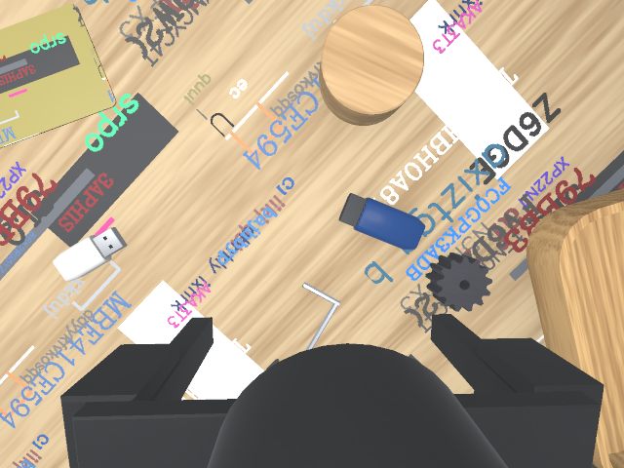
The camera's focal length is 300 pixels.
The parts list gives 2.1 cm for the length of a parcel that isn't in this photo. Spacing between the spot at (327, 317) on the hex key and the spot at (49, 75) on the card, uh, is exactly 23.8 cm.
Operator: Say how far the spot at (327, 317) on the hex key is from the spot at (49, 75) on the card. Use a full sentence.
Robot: Between the spot at (327, 317) on the hex key and the spot at (49, 75) on the card, the distance is 23.8 cm.
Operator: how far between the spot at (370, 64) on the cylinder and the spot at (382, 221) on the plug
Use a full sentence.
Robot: The segment joining the spot at (370, 64) on the cylinder and the spot at (382, 221) on the plug has a length of 9.1 cm.
